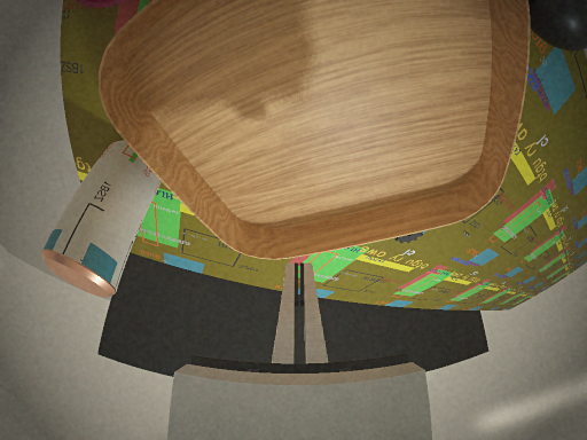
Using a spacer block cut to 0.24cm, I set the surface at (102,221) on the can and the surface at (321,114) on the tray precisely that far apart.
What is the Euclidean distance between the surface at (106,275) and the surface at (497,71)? 30.3cm.
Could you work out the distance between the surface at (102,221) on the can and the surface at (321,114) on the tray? 0.24cm can't be right. It looks like about 16.9cm.
